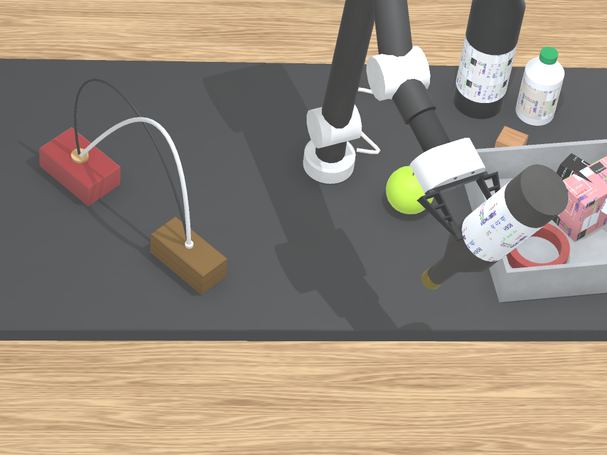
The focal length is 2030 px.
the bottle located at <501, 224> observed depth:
2.74 m
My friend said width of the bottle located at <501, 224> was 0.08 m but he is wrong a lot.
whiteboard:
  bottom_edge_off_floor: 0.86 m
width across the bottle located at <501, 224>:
0.07 m
